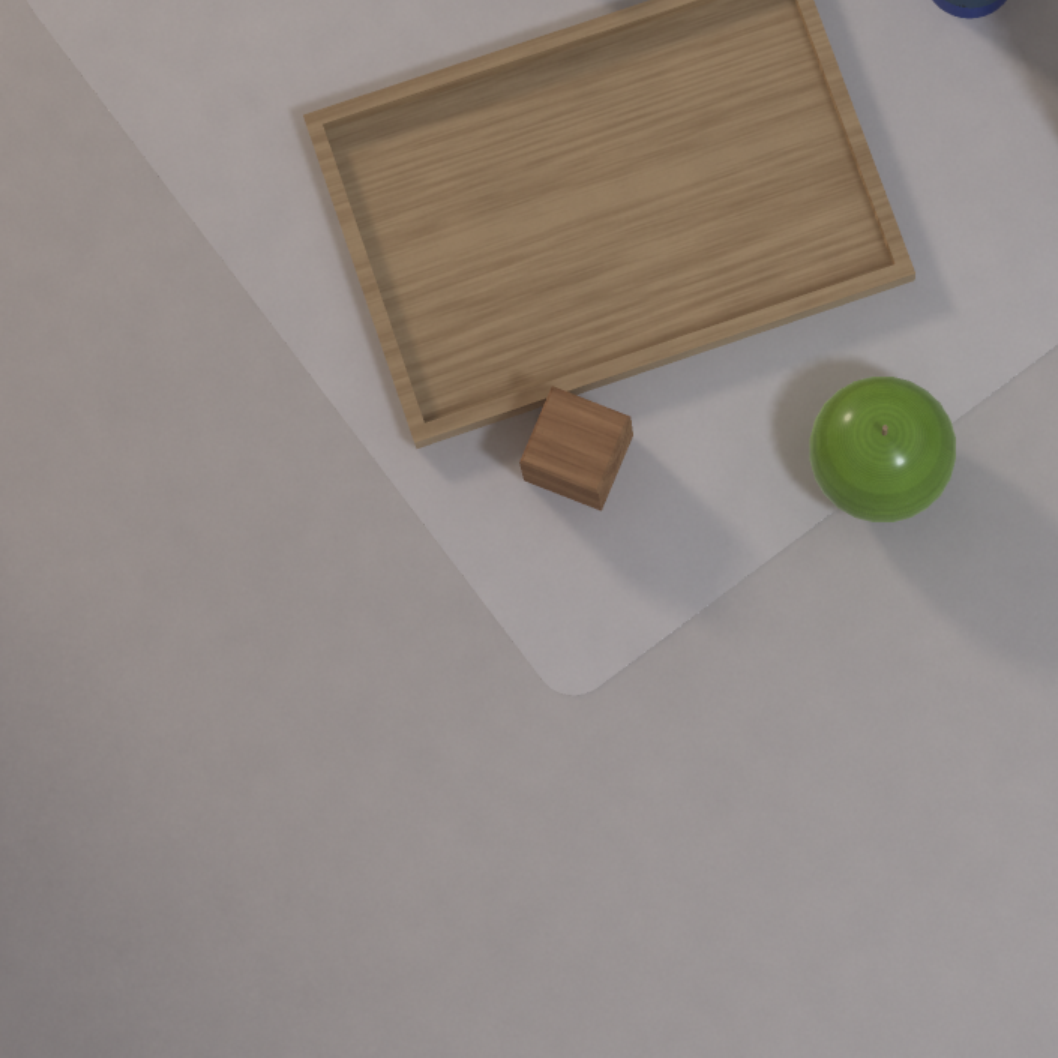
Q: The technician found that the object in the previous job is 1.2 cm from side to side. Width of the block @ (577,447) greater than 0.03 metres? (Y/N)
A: Y
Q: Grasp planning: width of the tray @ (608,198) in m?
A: 0.17
